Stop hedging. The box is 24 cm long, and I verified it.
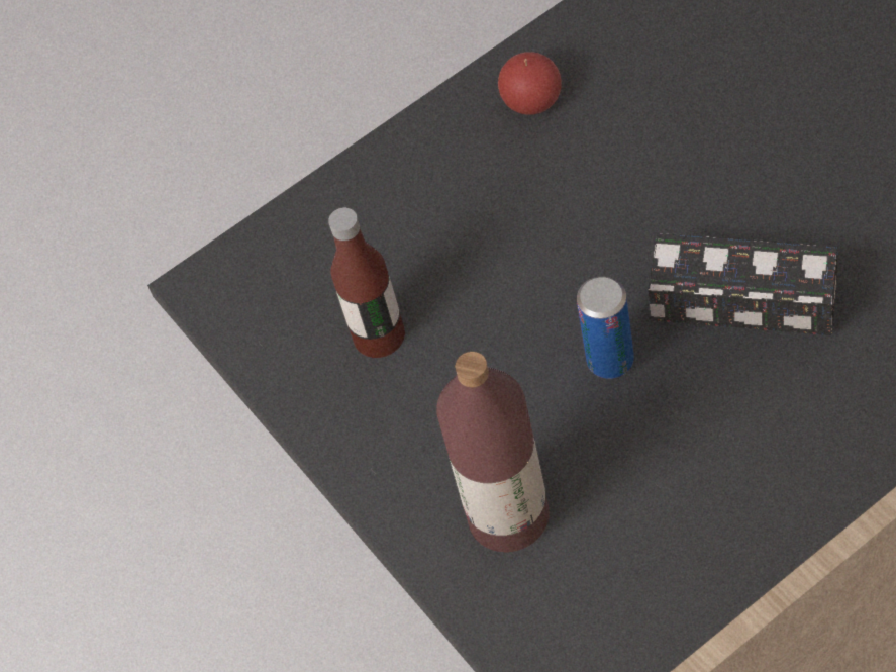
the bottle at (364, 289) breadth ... 7 cm.
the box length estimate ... 24 cm.
